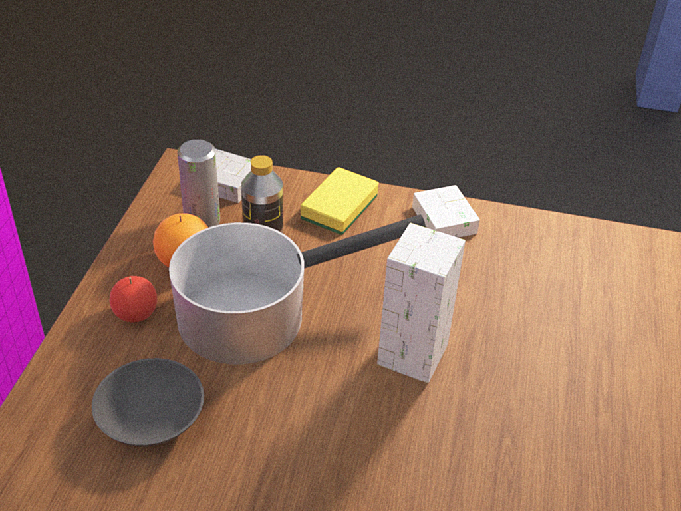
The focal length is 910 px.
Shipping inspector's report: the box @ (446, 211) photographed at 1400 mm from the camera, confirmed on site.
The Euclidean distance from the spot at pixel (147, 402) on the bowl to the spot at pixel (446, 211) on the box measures 544 mm.
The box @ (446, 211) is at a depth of 1400 mm.
